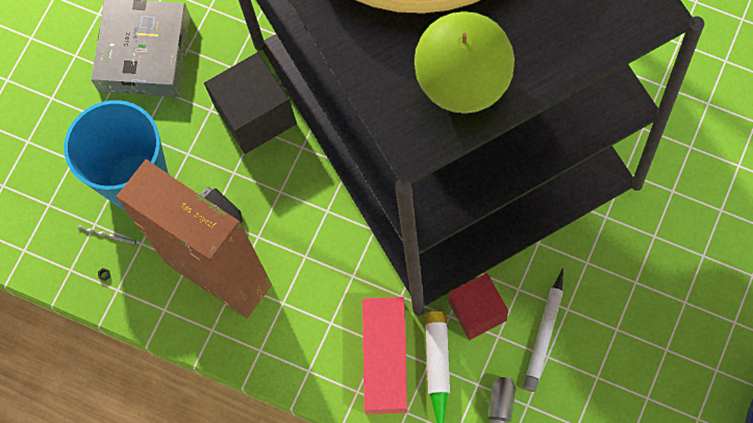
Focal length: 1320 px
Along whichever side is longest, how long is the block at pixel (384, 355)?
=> It measures roughly 0.1 meters.
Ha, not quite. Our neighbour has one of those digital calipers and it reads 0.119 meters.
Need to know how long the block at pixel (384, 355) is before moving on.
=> It's 0.119 meters long.
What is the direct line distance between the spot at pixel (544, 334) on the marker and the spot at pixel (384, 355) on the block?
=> I get 0.166 meters.
